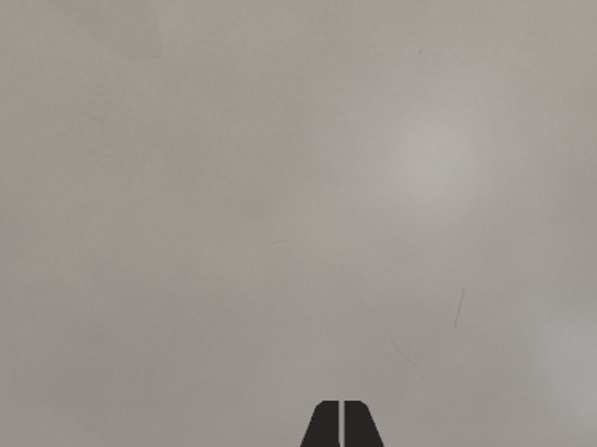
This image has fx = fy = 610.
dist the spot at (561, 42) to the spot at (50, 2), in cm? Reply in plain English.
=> Estimated: 8.7 centimetres.
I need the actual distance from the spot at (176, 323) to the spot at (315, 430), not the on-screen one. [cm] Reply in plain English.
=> That's roughly 5.8 centimetres.
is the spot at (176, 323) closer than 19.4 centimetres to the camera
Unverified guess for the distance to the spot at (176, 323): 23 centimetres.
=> yes
